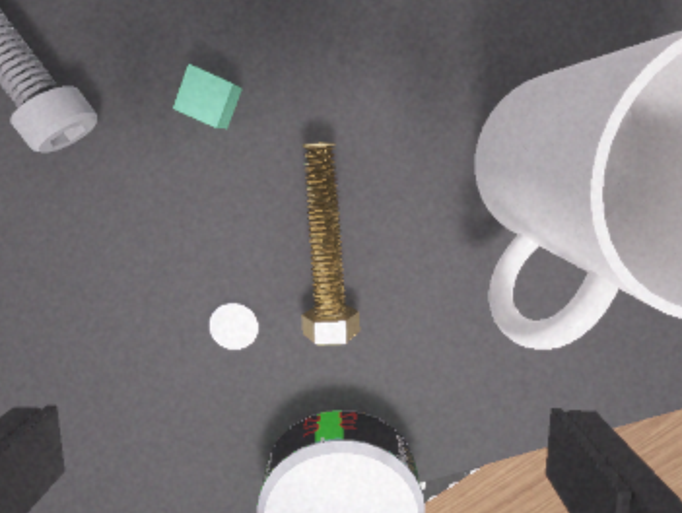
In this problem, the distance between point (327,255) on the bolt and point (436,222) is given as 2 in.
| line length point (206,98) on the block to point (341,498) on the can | 7 in |
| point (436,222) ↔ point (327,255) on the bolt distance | 2 in |
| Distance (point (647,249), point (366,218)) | 4 in |
